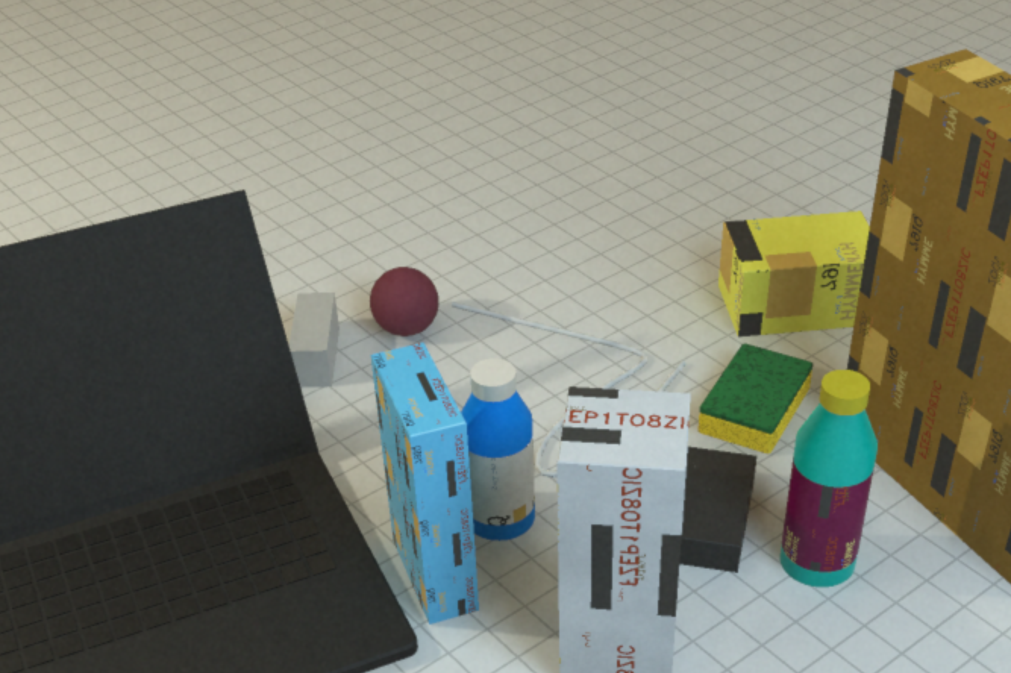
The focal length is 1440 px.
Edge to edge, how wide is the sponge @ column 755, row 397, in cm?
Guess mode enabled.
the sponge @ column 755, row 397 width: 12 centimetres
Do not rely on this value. 6.5 centimetres
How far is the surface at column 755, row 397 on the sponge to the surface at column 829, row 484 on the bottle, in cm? 18.8 centimetres
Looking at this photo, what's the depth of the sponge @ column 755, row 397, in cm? 109.4 centimetres
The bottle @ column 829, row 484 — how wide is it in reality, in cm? 5.1 centimetres
